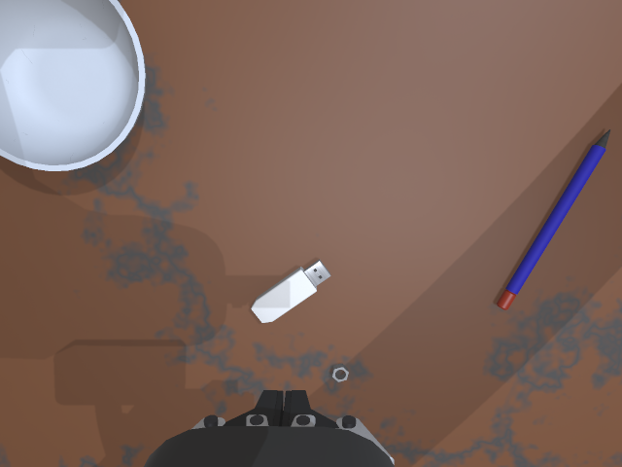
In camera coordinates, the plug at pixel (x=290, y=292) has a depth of 245mm.
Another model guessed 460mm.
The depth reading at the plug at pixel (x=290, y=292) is 245mm.
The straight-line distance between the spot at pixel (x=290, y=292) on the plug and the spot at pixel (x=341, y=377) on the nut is 69mm.
